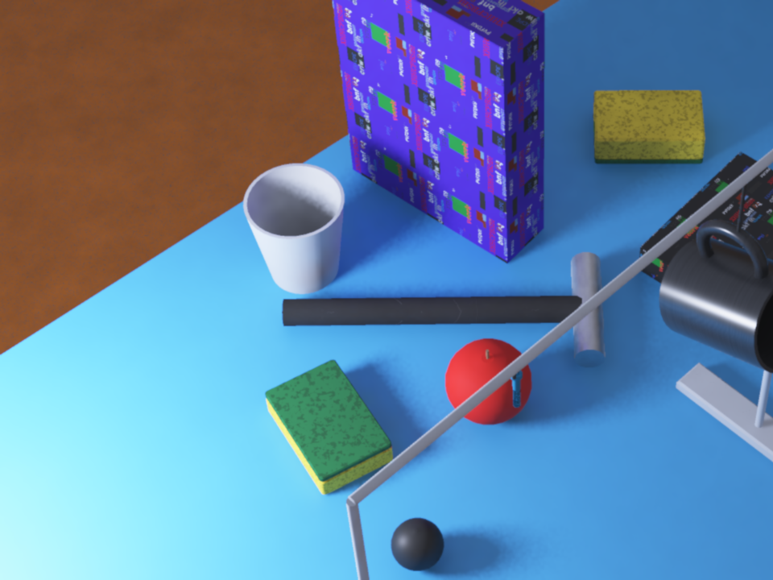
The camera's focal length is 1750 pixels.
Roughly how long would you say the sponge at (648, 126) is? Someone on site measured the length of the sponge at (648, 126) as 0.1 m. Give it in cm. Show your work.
Actual span ≈ 10.0 cm (as stated)
There's nothing to calculate: the length is 10.0 cm.
